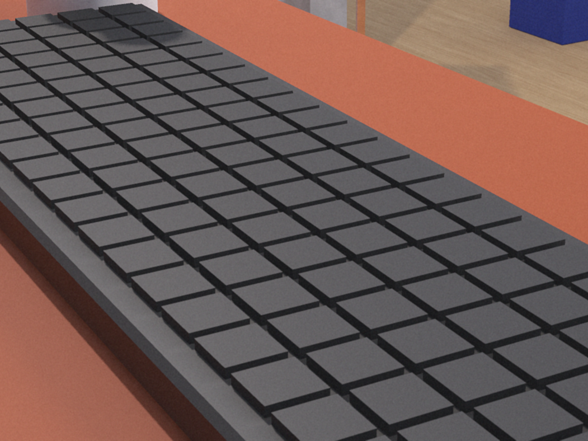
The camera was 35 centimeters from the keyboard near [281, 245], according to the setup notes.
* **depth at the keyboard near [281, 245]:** 35 centimeters
